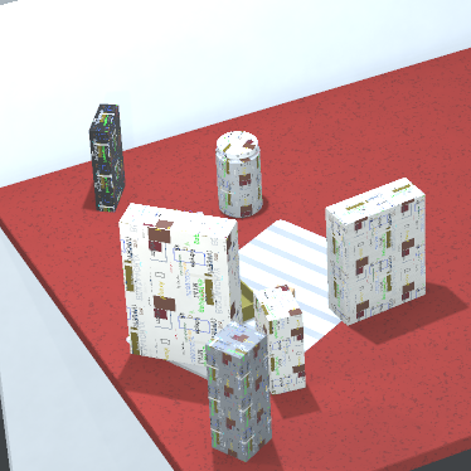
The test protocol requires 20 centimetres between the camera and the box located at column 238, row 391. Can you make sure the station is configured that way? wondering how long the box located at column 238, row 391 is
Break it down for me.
Depth ~ 434.7 cm
Endpoints: (235, 322), (242, 459)
Span in the image = sqrt((242 - 235)**2 + (459 - 322)**2) = 137 px
Focal length ~ 2630 px
Actual span = depth * span in the image / focal length = 434.7 * 137 / 2630 = 22.6 cm
